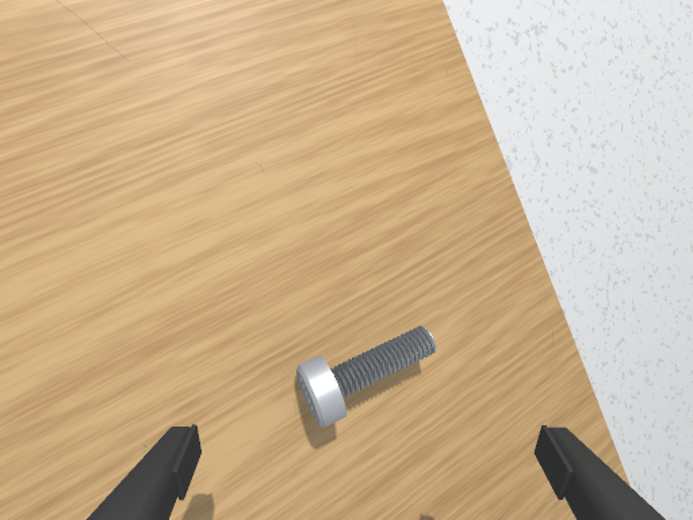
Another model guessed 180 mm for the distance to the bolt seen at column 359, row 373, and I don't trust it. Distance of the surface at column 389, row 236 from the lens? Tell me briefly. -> 216 mm or so.
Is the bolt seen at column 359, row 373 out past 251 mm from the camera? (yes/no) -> No
